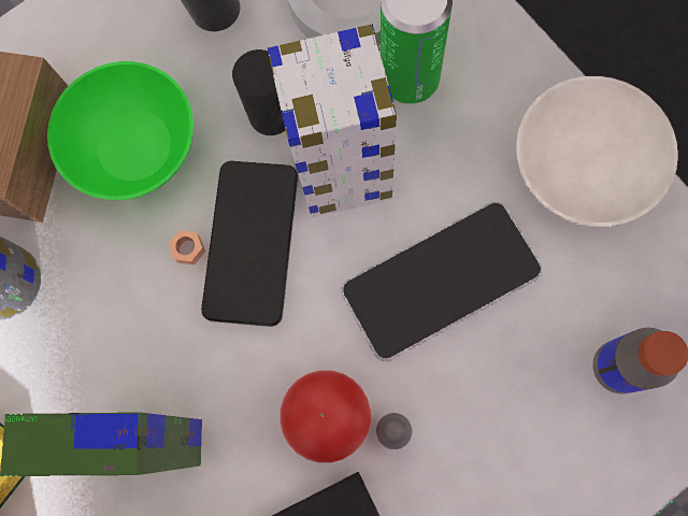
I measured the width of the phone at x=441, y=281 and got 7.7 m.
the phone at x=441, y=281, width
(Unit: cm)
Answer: It looks closer to 7.7 centimetres, so I'd double-check that 7.7 m.
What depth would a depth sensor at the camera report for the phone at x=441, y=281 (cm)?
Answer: 66.3 centimetres.
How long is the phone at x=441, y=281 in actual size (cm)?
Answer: 15.7 centimetres.
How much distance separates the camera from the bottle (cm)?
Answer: 55.5 centimetres.
